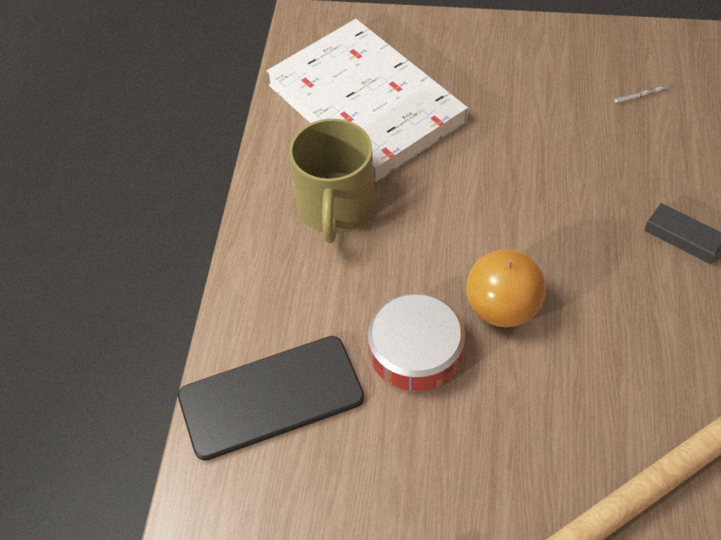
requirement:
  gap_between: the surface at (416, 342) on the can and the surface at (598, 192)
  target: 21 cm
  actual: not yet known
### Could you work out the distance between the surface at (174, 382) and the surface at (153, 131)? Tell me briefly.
It's about 62 cm.

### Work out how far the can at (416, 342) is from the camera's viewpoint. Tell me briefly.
Somewhere near 82 cm.

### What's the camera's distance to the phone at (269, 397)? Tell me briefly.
Depth: 83 cm.

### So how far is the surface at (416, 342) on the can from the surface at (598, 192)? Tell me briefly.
27 cm

